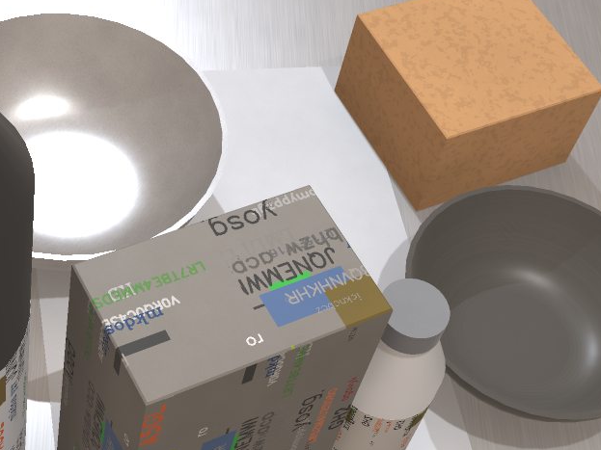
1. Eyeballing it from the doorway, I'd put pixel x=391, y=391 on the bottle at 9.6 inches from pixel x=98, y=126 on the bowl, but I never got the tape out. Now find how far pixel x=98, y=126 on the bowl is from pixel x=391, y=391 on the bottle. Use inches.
Approximately 10.6 inches.
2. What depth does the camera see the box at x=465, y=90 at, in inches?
Approximately 29.1 inches.
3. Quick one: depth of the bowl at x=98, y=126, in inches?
Approximately 29.7 inches.
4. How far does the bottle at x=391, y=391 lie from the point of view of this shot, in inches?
Approximately 22.7 inches.
